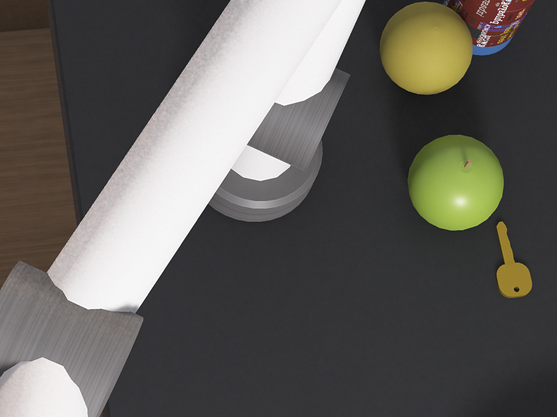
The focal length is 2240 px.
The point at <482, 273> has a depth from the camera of 159 centimeters.
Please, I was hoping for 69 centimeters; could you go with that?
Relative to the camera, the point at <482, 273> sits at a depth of 159 centimeters.
